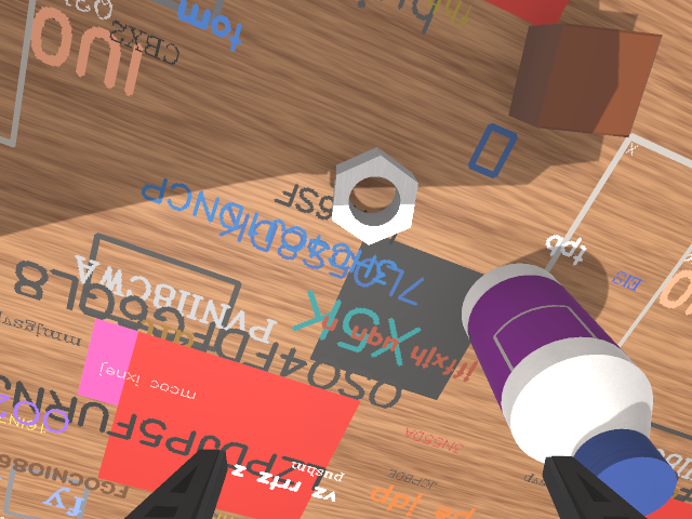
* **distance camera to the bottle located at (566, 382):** 19 cm
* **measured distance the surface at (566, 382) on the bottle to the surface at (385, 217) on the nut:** 11 cm
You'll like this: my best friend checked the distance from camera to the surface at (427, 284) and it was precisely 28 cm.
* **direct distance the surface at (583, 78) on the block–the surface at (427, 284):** 13 cm
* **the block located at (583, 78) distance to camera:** 20 cm
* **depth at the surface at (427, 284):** 28 cm
